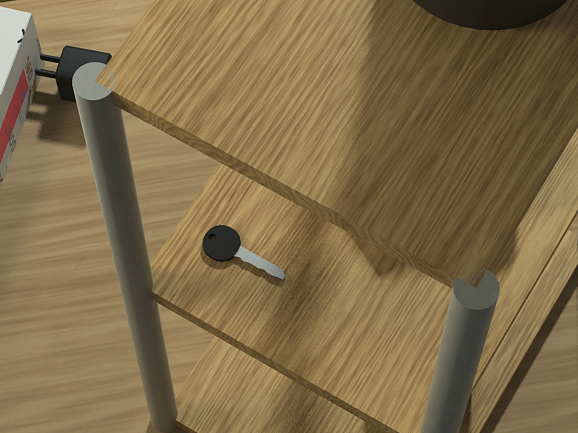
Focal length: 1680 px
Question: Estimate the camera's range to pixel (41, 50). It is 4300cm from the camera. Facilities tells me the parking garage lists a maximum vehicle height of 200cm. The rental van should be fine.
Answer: Roughly 121.9cm. The 4300cm figure must have the wrong number or unit.

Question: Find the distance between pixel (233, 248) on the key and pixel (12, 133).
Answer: approx. 32.5cm

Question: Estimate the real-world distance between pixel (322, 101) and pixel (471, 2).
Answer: approx. 7.3cm

